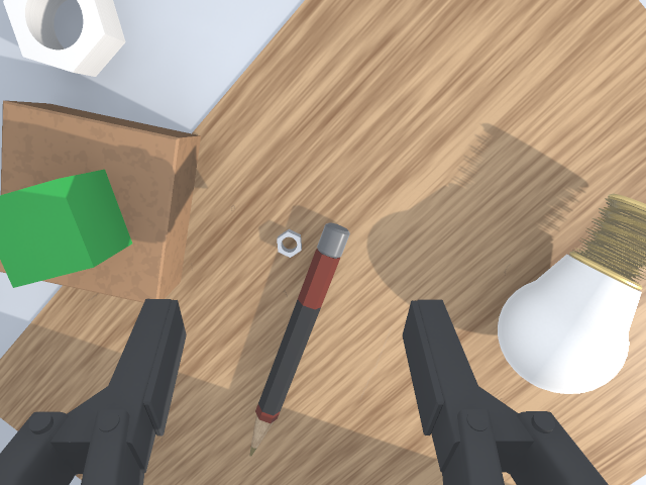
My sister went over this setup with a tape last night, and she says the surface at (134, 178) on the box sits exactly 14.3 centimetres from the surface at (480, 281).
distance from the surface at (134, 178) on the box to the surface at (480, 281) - 14.3 centimetres.
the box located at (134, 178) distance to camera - 15.4 centimetres.
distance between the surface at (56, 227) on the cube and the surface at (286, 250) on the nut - 8.6 centimetres.
